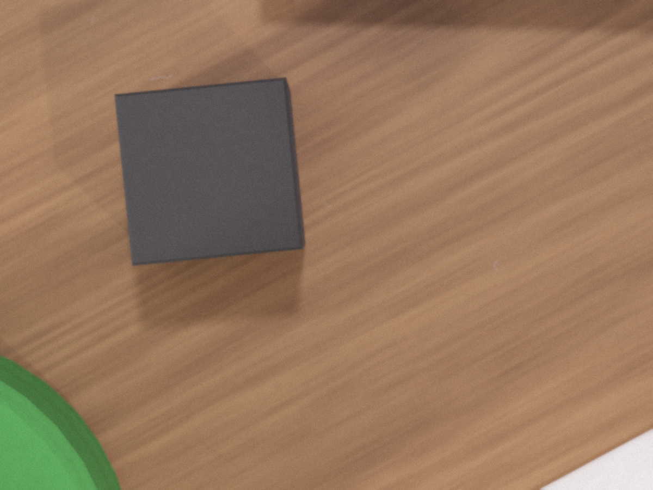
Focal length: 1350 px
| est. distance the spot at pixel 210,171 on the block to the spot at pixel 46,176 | 7 centimetres. |
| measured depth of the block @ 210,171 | 34 centimetres. |
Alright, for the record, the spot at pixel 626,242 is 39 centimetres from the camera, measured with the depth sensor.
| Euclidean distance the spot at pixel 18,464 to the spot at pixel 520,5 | 19 centimetres. |
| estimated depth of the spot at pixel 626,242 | 39 centimetres. |
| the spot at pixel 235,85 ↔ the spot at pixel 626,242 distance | 13 centimetres. |
